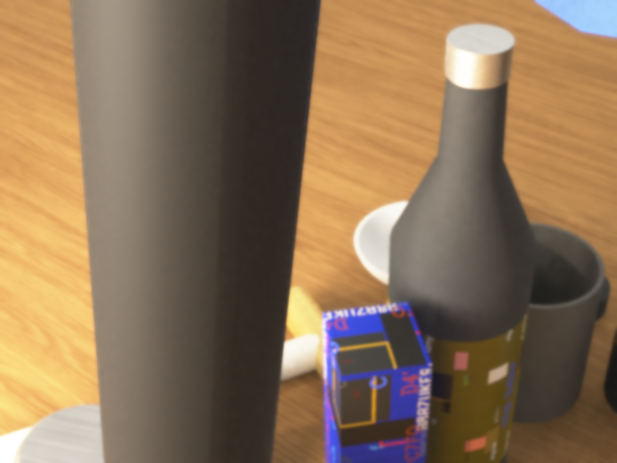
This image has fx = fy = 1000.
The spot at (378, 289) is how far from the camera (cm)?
77.3 cm
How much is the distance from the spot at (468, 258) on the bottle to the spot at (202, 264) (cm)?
25.1 cm
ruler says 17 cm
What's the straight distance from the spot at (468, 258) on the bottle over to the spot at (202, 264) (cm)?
17 cm
